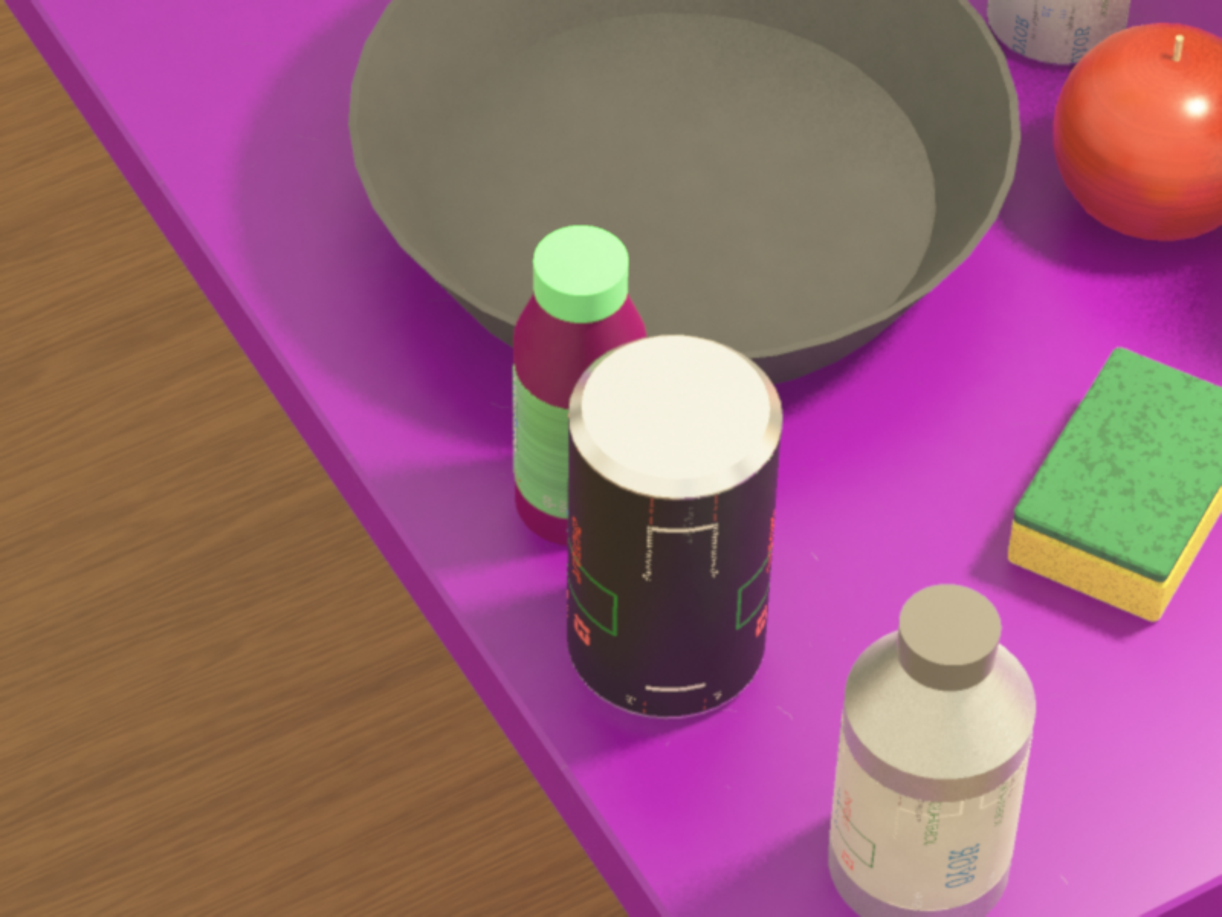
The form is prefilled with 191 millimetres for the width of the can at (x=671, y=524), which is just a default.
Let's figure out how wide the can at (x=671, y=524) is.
Approximately 65 millimetres.
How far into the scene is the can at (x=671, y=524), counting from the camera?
Approximately 1198 millimetres.
